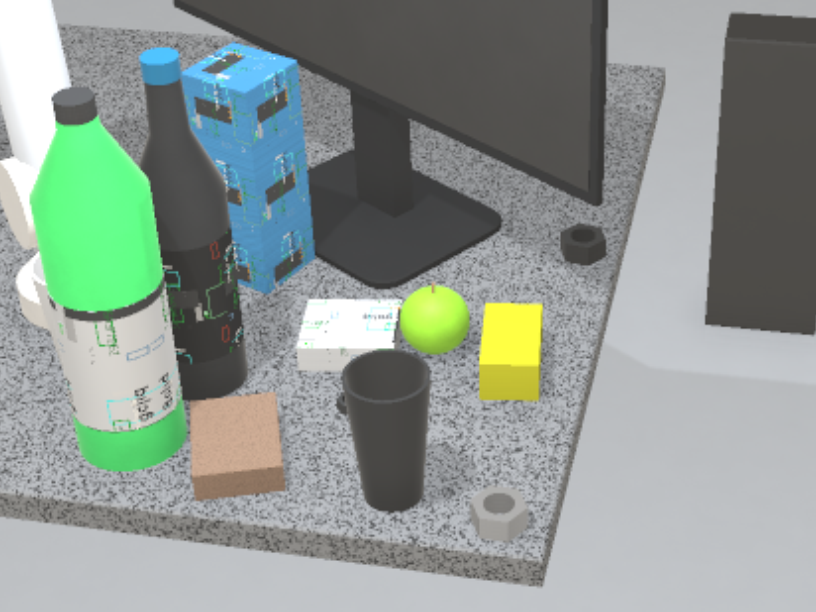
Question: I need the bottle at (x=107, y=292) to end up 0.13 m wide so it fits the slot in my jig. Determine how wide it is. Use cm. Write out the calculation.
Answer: Depth: about 124.0 cm
Endpoints: (49, 289), (161, 267)
Apparent span = sqrt((161 - 49)^2 + (289 - 267)^2) = 114 px
Focal length: about 1660 px
True span = depth * apparent span / focal length = 124.0 * 114 / 1660 = 8.5 cm
